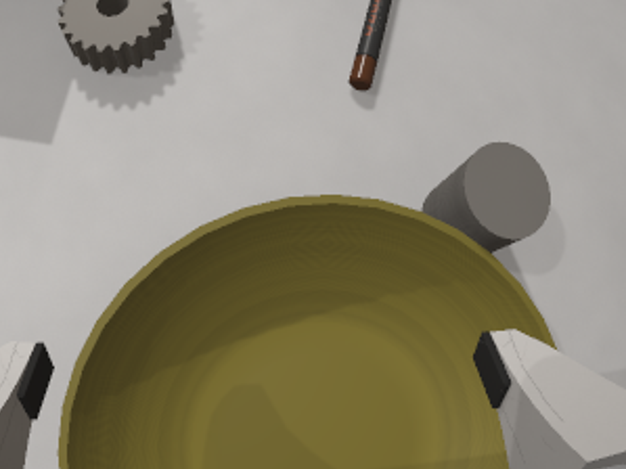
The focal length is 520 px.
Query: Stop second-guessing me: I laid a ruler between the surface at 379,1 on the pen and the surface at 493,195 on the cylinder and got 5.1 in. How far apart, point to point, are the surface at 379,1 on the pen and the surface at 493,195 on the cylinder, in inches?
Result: 5.1
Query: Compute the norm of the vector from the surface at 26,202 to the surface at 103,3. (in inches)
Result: 4.3
